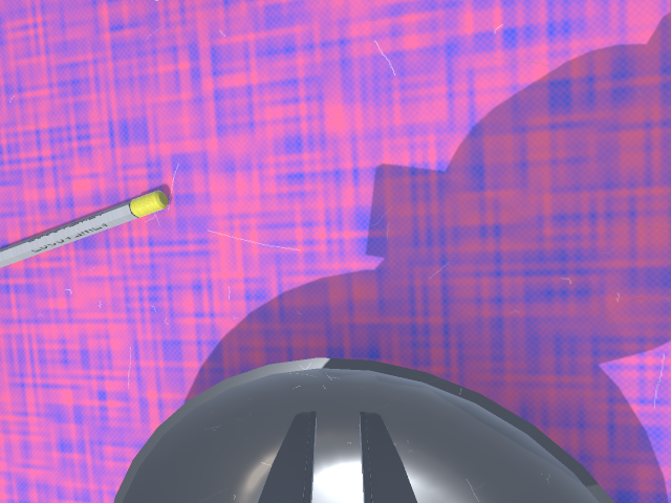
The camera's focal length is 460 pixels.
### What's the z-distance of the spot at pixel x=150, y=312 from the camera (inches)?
7.3

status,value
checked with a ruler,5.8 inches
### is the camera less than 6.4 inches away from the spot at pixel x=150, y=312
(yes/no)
Yes

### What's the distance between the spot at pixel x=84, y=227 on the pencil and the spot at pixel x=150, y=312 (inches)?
1.3

